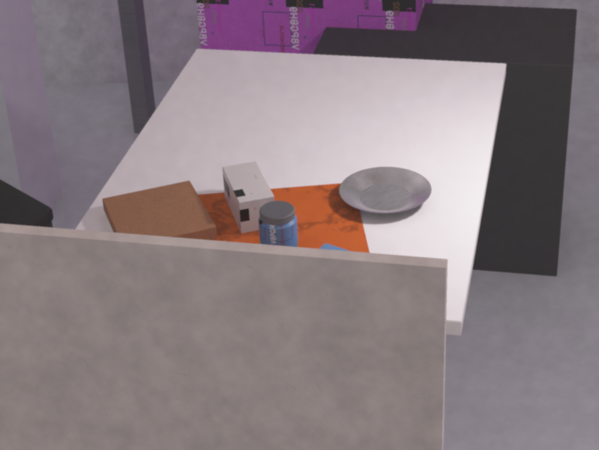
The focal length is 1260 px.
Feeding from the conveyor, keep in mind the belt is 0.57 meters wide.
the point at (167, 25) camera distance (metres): 4.9
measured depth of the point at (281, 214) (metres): 2.15
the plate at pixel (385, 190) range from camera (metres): 2.39
